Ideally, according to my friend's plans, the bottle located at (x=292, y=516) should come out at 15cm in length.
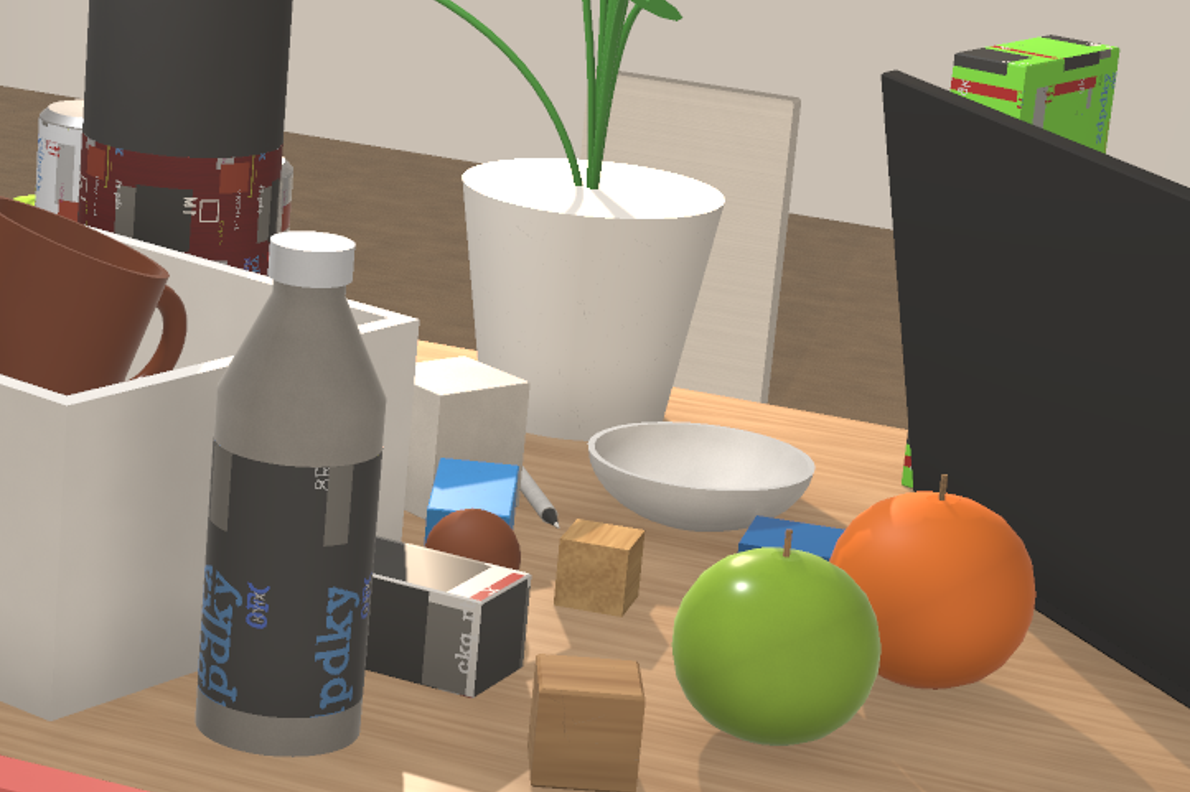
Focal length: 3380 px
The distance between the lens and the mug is 127.3cm.
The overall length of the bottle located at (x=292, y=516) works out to 18.8cm.
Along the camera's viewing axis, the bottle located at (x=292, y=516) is 118.7cm out.
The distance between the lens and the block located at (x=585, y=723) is 119.5cm.
